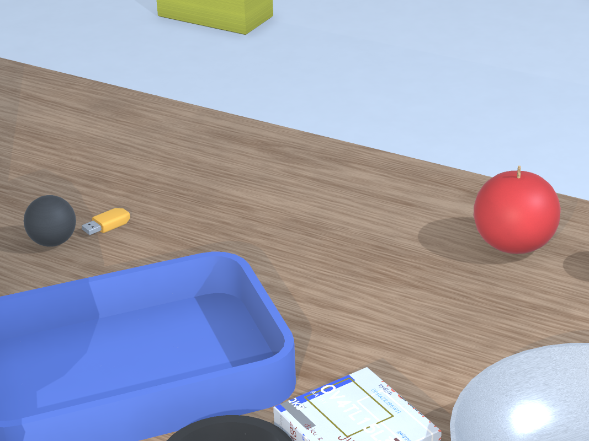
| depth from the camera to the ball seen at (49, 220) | 1.179 meters |
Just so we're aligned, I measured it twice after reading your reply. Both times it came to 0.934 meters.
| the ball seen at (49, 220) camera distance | 0.934 meters |
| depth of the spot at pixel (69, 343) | 0.857 meters |
